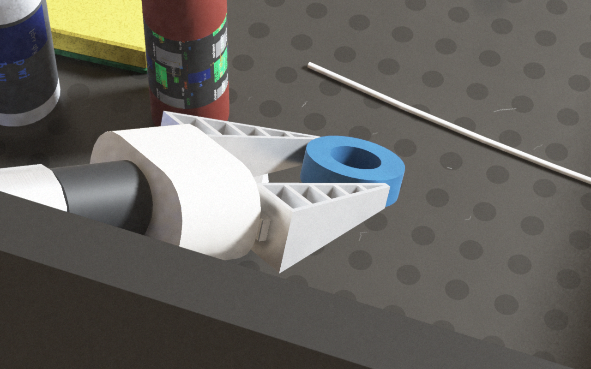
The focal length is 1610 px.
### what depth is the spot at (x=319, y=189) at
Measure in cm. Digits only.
91.8

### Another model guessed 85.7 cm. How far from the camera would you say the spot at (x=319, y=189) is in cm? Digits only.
91.8

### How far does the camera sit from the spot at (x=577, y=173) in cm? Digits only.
119.7

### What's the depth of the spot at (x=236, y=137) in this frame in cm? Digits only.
95.1

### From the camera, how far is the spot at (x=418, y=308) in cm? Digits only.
113

